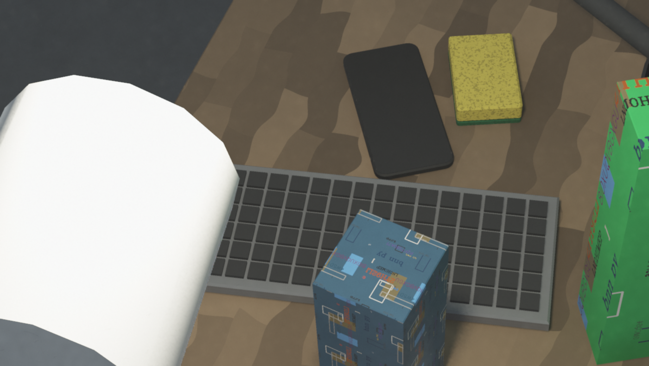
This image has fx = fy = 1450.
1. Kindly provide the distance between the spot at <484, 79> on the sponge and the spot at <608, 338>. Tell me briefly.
That's roughly 29.7cm.
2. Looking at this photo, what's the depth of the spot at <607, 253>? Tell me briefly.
About 107.9cm.
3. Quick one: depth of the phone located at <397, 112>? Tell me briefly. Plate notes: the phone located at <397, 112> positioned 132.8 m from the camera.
It looks closer to 132.8cm, so I'd double-check that 132.8 m.
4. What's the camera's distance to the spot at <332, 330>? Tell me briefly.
104.6cm or so.
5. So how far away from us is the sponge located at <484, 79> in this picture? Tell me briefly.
Maybe 132.6cm.
